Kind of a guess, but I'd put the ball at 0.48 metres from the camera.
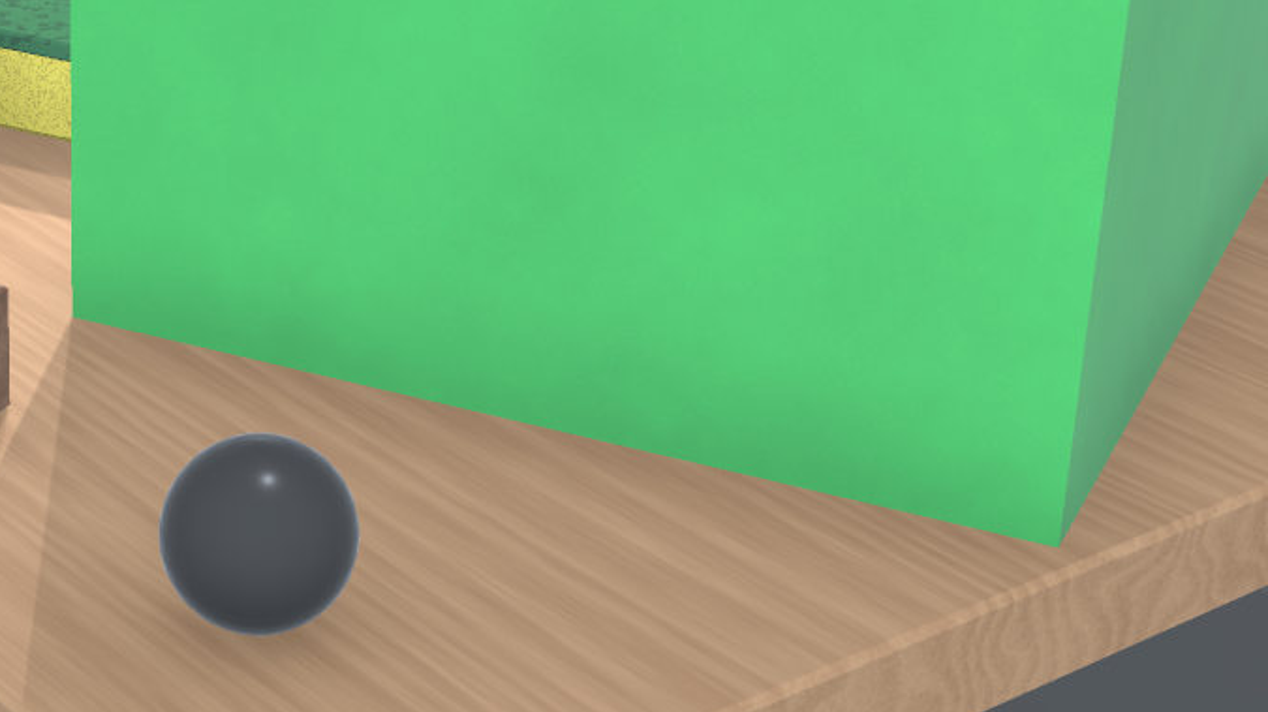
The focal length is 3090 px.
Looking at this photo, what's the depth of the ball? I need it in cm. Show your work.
Physical size ≈ 4.1 cm
Edge pixels: (160, 533), (357, 533)
Size in pixels = 357 − 160 = 197 px
Distance from the camera = focal length × physical size / size in pixels = 3090 × 4.1 / 197 = 64.3 cm
